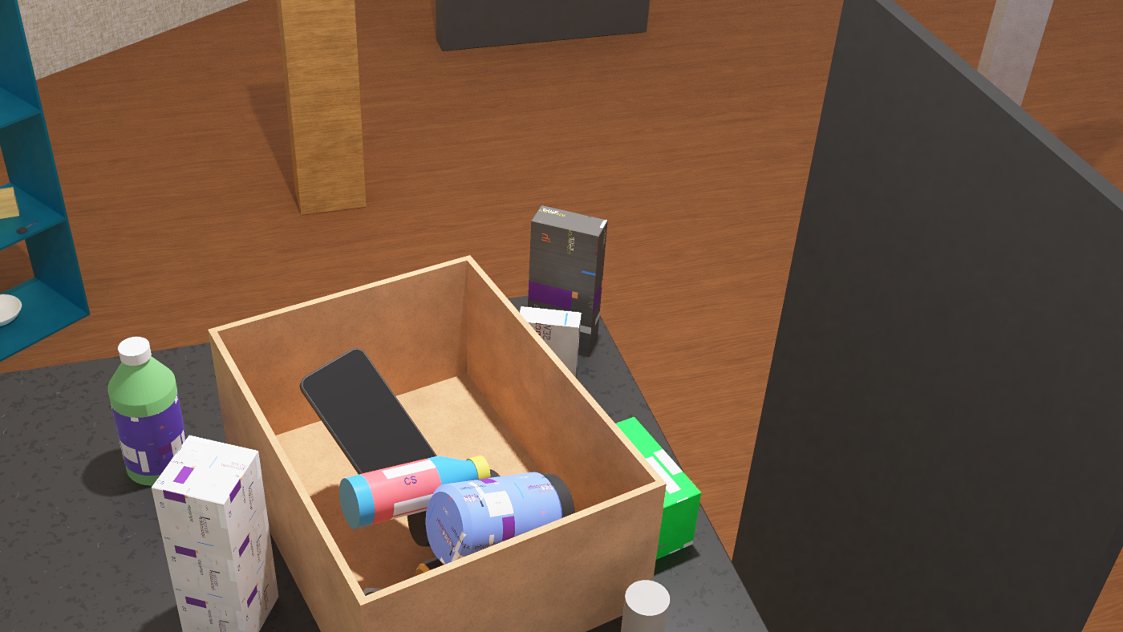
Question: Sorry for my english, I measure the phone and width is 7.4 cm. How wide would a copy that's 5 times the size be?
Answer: 37 cm

